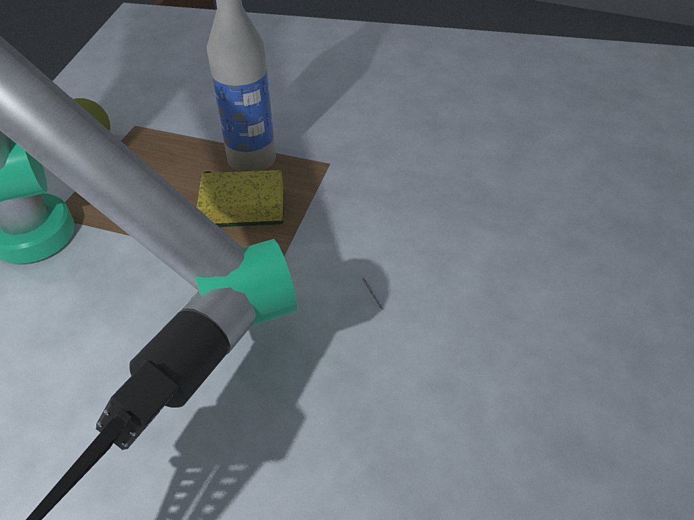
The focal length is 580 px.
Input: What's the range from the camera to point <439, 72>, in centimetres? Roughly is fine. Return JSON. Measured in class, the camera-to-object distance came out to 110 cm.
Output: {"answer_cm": 110}
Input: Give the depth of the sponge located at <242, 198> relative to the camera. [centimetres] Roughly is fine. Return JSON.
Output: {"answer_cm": 80}
